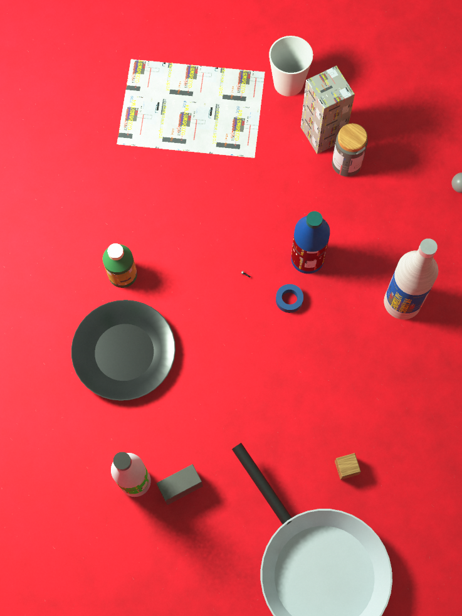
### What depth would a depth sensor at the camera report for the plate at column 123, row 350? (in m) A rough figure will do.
2 m

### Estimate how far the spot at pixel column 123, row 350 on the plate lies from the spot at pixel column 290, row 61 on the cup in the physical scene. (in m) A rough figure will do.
0.7 m

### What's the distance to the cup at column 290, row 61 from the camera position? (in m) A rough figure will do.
2.2 m

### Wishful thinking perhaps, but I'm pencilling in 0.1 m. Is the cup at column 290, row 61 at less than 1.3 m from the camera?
no

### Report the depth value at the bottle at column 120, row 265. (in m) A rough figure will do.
2 m

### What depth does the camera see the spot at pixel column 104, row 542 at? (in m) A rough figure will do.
1.9 m

